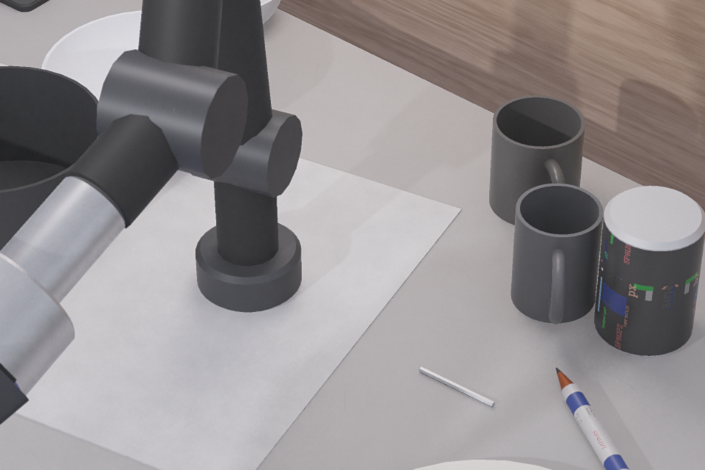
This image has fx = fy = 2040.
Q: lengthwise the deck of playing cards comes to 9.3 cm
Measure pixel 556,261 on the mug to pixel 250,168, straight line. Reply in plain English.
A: Close to 23 cm.
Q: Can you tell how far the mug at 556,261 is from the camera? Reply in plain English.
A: 149 cm from the camera.
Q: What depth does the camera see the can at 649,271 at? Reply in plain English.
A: It's 146 cm away.
